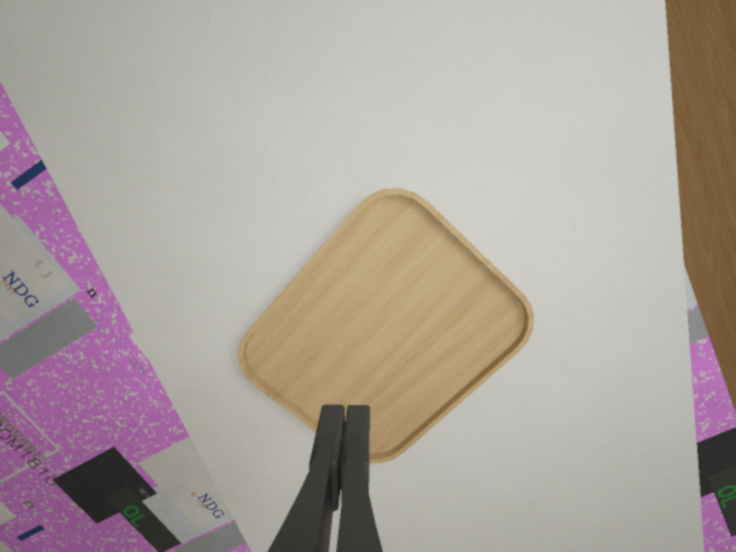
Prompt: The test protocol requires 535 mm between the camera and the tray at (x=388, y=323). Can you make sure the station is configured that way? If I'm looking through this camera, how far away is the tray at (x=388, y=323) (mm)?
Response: 256

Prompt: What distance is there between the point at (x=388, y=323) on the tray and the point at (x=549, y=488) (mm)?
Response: 214

